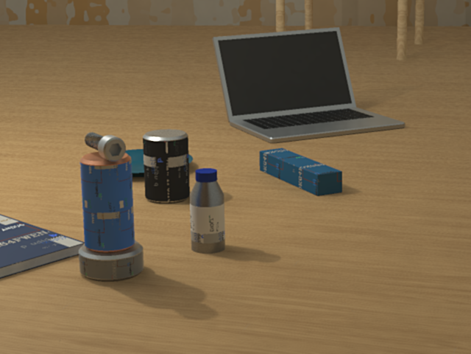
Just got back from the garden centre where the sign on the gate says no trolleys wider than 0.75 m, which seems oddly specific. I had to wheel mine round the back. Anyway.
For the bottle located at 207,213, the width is 0.05 m.
